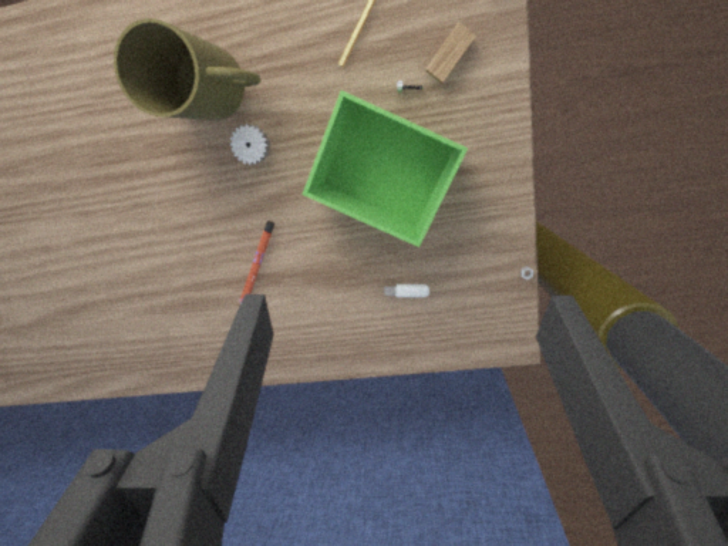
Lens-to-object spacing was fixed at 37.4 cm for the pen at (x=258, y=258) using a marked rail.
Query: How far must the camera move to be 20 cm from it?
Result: 17.4 cm
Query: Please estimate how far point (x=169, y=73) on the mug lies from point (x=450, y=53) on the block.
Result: 21.9 cm
